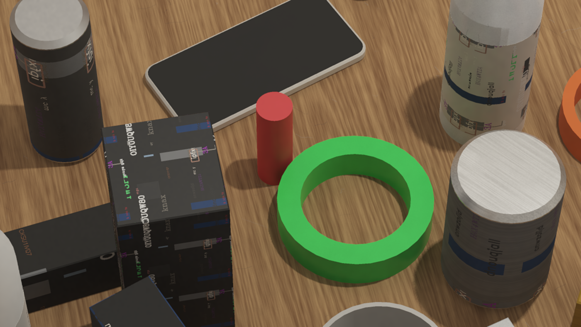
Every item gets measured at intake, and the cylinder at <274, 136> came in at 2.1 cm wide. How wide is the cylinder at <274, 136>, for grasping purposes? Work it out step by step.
Real span ~ 2.1 cm, as given
So the width is 2.1 cm.
